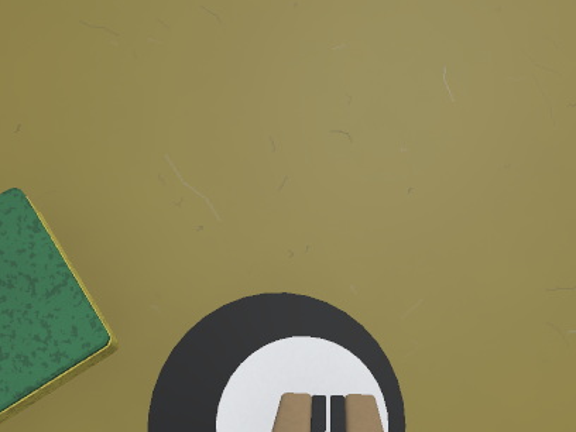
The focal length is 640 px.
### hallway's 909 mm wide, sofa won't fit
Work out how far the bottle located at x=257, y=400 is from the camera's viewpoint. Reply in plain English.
The distance from the camera to the bottle located at x=257, y=400 is 111 mm.

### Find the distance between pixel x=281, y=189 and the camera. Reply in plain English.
Measured from the camera, pixel x=281, y=189 is 269 mm away.

